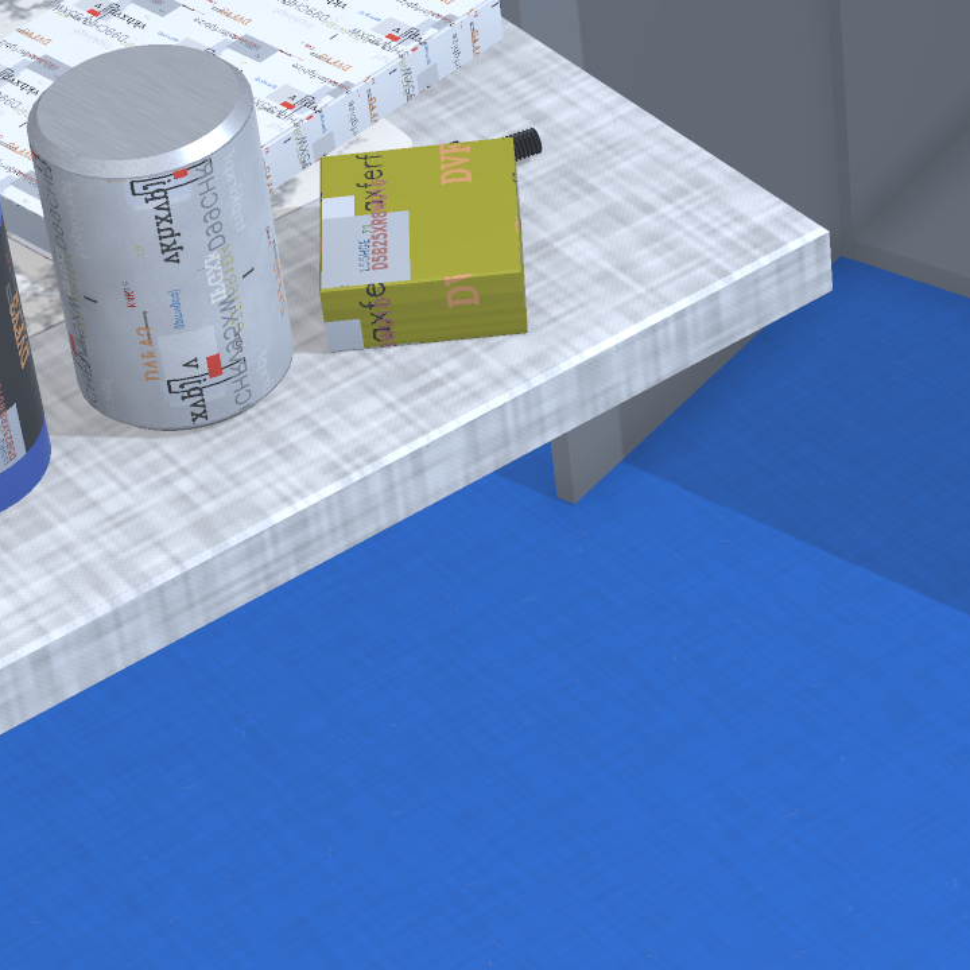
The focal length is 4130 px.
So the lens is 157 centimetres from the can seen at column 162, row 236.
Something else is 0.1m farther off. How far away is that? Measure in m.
It works out to 1.67m.
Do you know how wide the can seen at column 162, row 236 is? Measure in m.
0.09m
